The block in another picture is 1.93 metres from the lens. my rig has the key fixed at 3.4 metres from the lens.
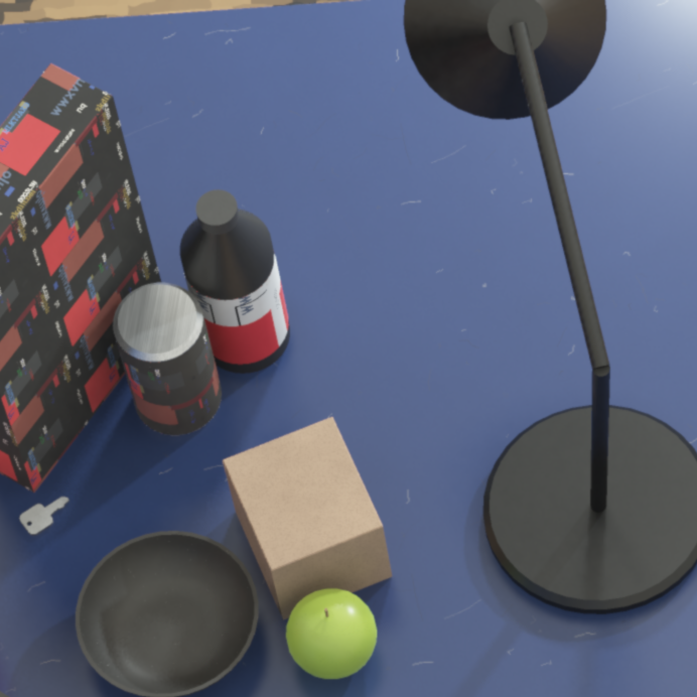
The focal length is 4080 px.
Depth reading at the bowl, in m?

3.34 metres

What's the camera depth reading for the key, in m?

3.4 metres

